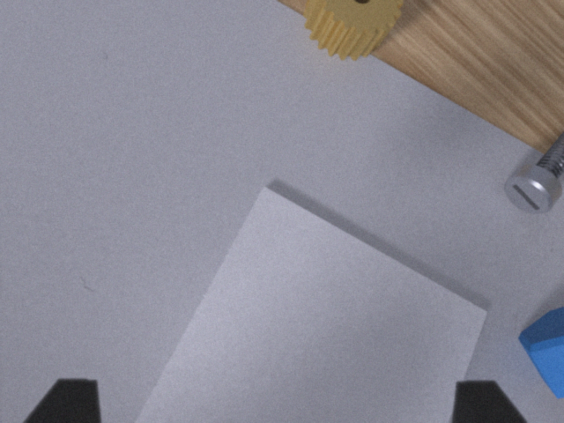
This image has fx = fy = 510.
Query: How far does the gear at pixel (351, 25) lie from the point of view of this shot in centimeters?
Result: 18.3 cm
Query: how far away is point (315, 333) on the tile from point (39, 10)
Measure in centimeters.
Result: 14.8 cm
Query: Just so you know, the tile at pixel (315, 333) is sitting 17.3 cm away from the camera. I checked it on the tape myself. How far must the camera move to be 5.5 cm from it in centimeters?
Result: 11.8 cm
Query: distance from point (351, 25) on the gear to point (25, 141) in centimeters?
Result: 12.1 cm
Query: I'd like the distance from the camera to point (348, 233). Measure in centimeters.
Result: 18.4 cm
